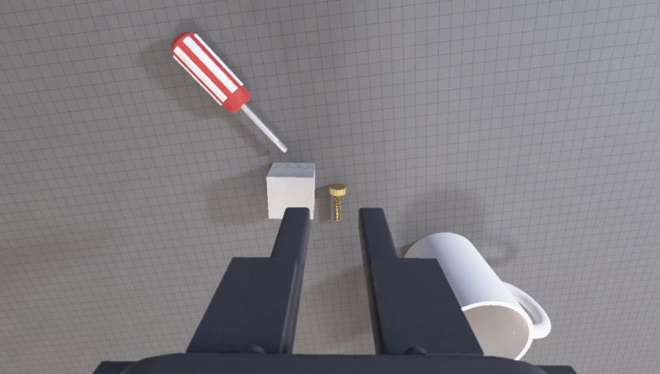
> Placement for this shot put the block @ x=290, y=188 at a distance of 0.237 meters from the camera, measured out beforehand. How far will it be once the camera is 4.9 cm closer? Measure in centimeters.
18.8 cm
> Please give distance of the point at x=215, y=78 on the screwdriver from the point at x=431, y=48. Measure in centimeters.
about 15.7 cm
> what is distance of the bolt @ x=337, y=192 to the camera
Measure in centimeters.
about 26.1 cm
